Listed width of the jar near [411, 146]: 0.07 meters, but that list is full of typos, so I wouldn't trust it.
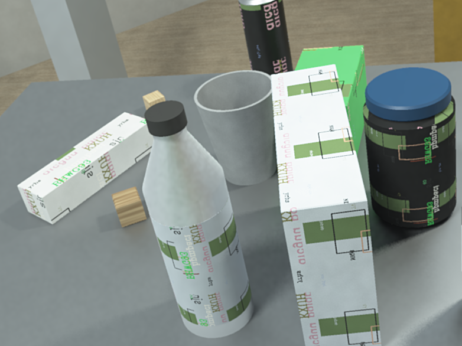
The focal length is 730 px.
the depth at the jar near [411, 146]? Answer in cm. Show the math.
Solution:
Physical span ~ 7.6 cm
Edge pixels: (366, 148), (455, 146)
Span in the image = sqrt((455 - 366)**2 + (148 - 146)**2) = 89 px
Distance from the camera = focal length * physical span / span in the image = 730 * 7.6 / 89 = 62.3 cm
